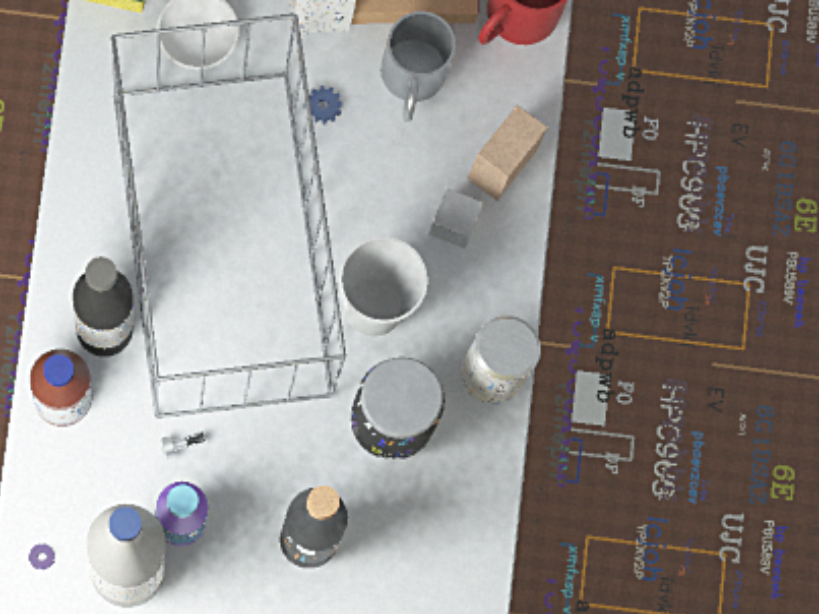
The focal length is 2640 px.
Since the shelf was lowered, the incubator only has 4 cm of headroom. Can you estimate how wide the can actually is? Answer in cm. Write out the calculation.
Distance from the camera: about 262.3 cm
Edge pixels: (472, 345), (530, 374)
Size in the image = sqrt((530 - 472)^2 + (374 - 345)^2) = 65 px
Physical size = distance from the camera * size in the image / focal length = 262.3 * 65 / 2640 = 6.5 cm
